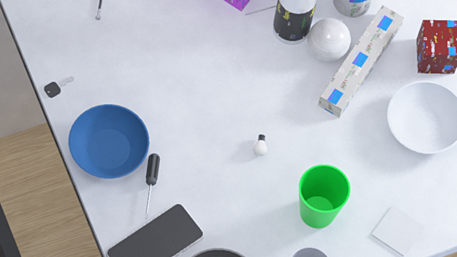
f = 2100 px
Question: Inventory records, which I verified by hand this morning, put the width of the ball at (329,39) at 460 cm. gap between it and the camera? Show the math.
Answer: 460 cm can't be right, so I'll go by the picture.
Physical span ~ 7.1 cm
Endpoints: (313, 54), (343, 24)
Span in pixels = sqrt((343 - 313)**2 + (54 - 24)**2) = 42 px
Depth = focal length * physical span / span in pixels = 2100 * 7.1 / 42 = 355.0 cm
